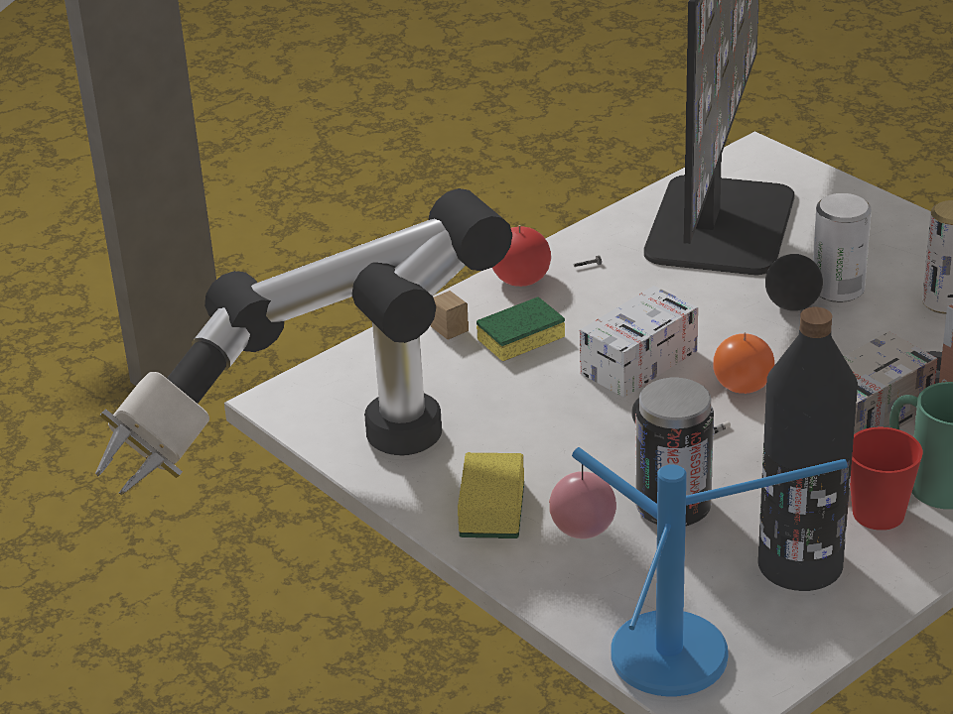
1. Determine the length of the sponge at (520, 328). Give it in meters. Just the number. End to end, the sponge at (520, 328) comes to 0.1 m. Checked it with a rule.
0.1
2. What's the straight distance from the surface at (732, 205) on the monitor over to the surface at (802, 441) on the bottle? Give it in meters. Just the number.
0.77
